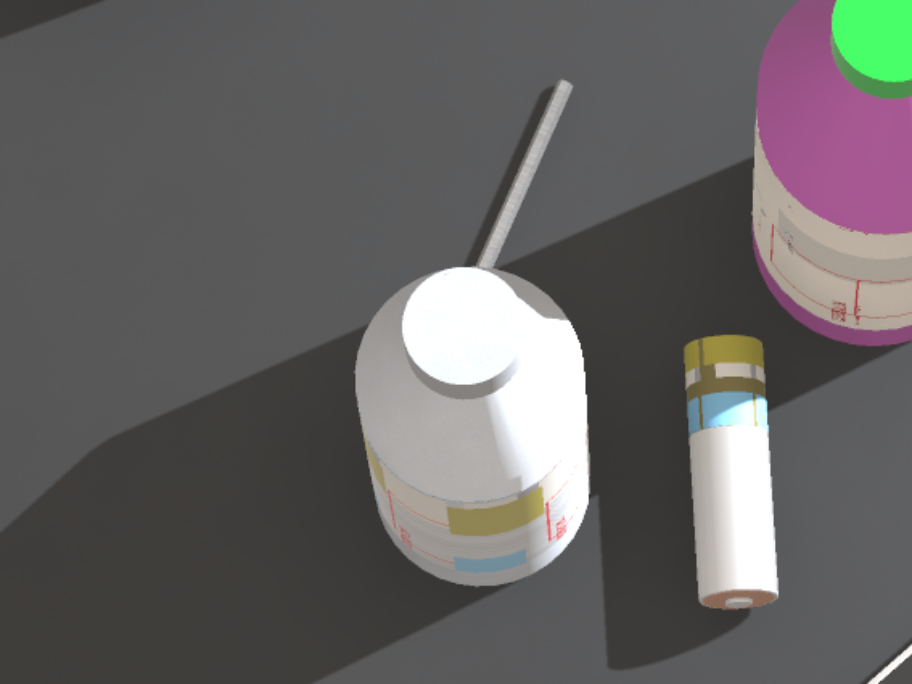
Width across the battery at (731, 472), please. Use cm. Around 2 cm, I'd say.
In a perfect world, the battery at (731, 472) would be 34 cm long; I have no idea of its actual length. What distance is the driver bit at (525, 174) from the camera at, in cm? The camera is 163 cm from the driver bit at (525, 174).
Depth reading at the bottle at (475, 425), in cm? Close to 149 cm.
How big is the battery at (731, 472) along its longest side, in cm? I make the battery at (731, 472) about 7 cm.
